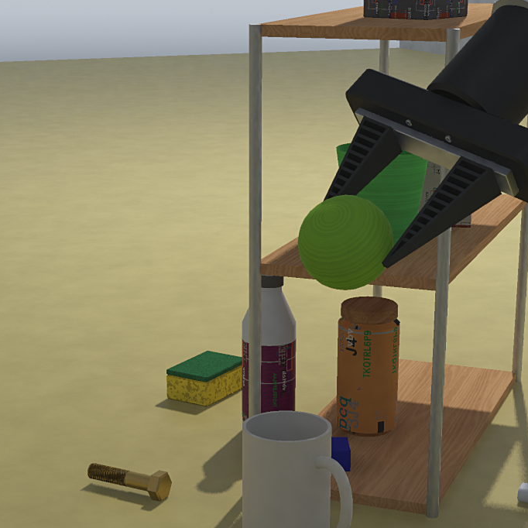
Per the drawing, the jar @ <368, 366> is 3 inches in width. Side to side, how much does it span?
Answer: 3 inches
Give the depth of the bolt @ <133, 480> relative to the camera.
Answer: about 61.3 inches
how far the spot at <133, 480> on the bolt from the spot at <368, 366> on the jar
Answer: about 13.1 inches
